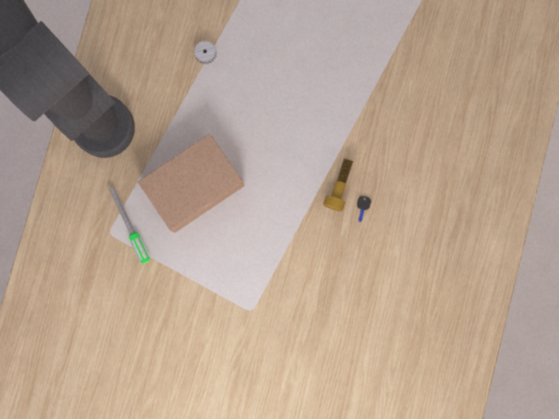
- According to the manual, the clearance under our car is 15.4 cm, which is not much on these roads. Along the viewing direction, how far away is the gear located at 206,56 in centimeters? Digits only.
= 116.9
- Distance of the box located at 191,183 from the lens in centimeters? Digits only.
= 111.1
